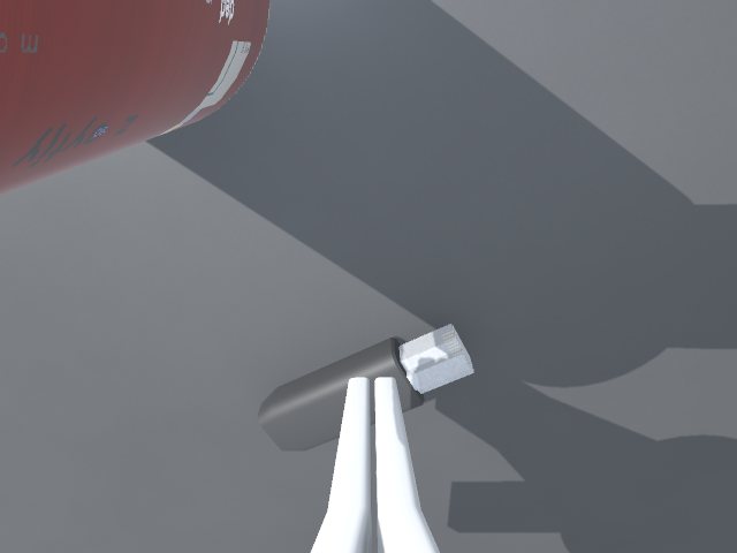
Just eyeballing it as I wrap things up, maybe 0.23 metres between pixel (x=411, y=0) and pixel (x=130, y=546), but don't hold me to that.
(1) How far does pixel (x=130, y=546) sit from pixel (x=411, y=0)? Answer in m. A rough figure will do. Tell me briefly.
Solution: Just about 0.19 metres.
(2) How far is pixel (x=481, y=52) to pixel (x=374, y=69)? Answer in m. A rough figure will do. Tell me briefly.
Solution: Approximately 0.02 metres.
